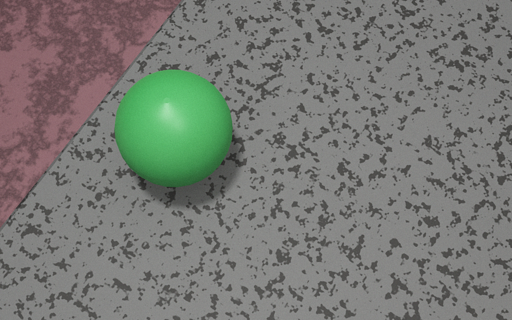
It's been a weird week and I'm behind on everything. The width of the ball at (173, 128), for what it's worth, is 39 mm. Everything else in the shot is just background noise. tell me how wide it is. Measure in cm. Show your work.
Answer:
Physical size = 3.9 cm (from the question)
There's nothing to calculate: the width is 3.9 cm.
